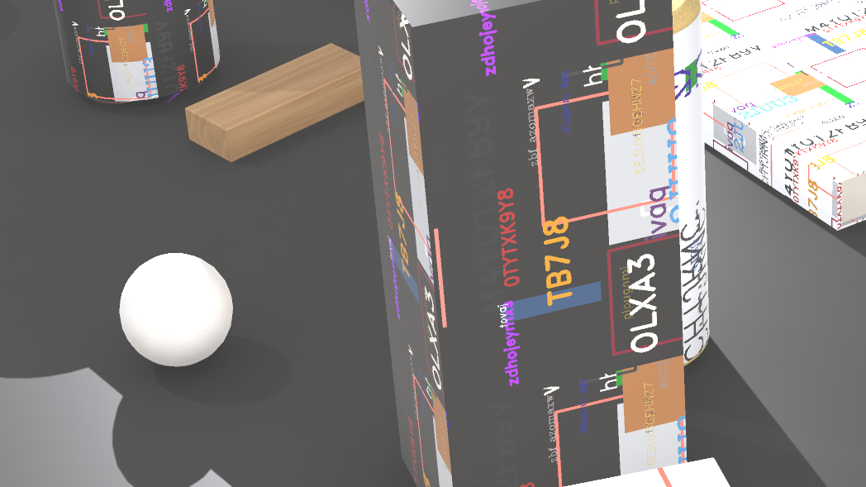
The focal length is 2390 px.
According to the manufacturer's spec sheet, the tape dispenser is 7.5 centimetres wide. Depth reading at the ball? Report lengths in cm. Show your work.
Real size: about 3.9 cm
Opposite edges: (136, 270), (216, 349)
Size in the image = sqrt((216 - 136)^2 + (349 - 270)^2) = 112 px
Distance = focal length * real size / size in the image = 2390 * 3.9 / 112 = 83.2 cm
